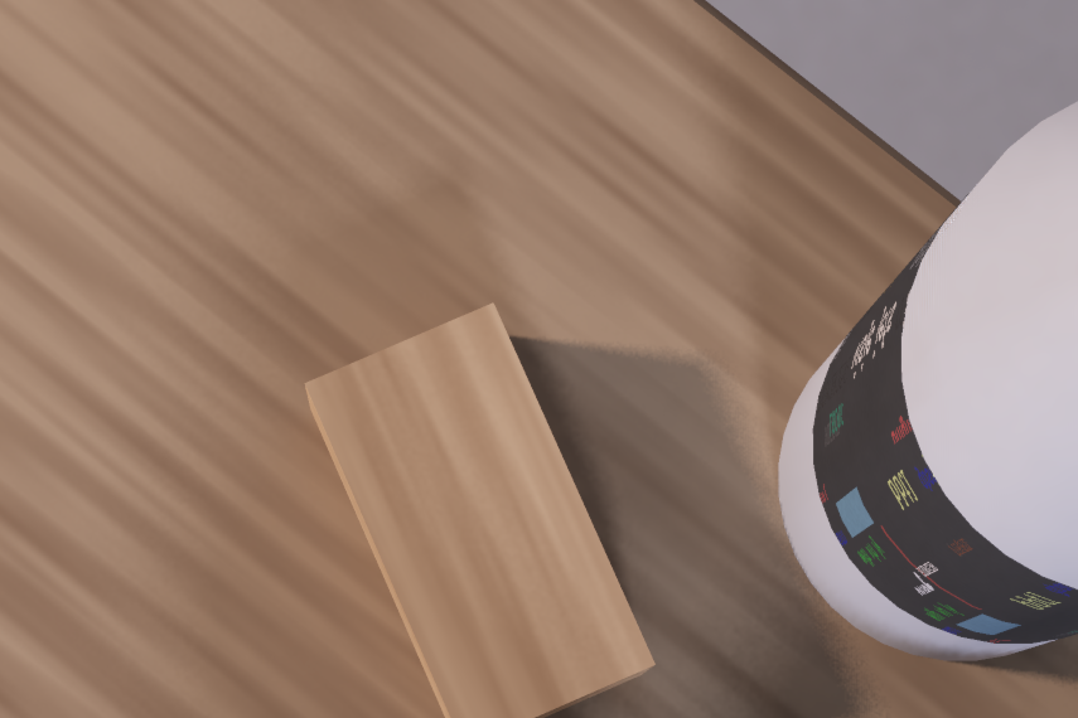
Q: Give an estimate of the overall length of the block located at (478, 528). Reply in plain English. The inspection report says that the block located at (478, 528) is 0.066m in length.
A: The longest visible dimension of the block located at (478, 528) is 0.066m.
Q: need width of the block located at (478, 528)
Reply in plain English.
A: Edge to edge, the block located at (478, 528) spans 0.035m.
